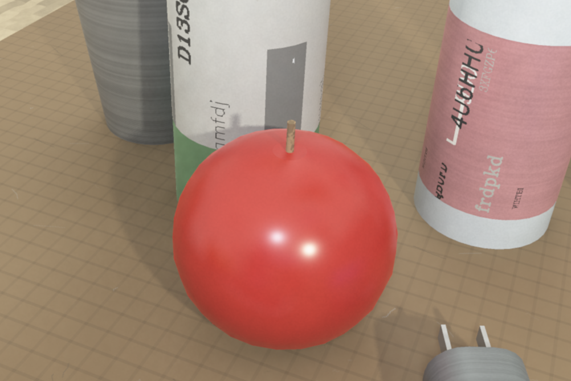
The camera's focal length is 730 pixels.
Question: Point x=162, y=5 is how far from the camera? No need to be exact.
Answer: 12 in

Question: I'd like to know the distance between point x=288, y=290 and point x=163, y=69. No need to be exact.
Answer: 6 in

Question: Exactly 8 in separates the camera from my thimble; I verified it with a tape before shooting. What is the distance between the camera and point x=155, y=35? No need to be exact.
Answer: 12 in

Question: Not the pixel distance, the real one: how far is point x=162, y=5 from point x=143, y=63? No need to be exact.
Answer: 1 in

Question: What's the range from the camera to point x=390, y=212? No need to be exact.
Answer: 9 in

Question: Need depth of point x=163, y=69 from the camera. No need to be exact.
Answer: 13 in

